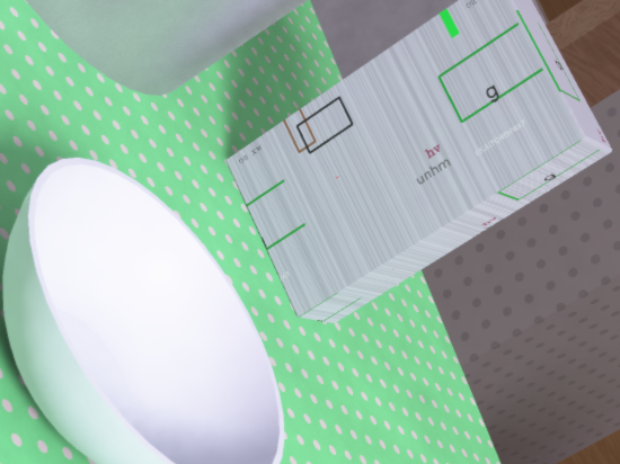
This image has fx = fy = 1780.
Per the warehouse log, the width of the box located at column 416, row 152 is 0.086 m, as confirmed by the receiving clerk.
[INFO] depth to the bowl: 0.622 m
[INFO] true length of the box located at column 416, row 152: 0.148 m
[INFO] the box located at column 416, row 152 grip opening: 0.086 m
